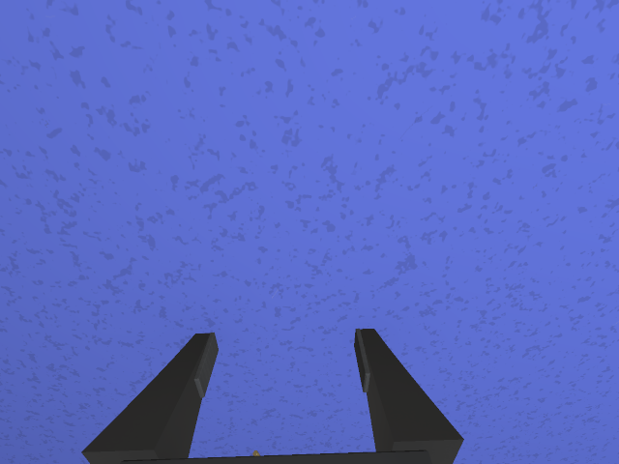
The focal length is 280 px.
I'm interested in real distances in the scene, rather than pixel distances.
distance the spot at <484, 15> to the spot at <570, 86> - 36 mm
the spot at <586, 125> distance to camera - 92 mm
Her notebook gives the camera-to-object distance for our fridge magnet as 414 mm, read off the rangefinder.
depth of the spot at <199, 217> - 104 mm
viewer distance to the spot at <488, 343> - 140 mm
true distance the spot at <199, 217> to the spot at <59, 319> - 85 mm
